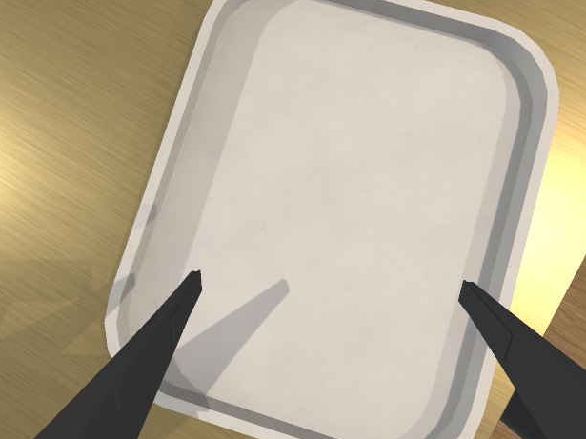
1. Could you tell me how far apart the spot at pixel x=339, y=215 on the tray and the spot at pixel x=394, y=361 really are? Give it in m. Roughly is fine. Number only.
0.1
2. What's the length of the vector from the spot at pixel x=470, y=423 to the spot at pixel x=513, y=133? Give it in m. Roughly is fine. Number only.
0.2
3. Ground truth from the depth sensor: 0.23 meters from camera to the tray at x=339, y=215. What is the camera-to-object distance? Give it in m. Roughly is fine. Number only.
0.23
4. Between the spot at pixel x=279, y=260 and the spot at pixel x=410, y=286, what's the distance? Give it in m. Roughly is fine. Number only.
0.09
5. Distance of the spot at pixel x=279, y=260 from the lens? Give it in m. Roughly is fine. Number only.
0.23
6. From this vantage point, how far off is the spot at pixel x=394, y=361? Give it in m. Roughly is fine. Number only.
0.22
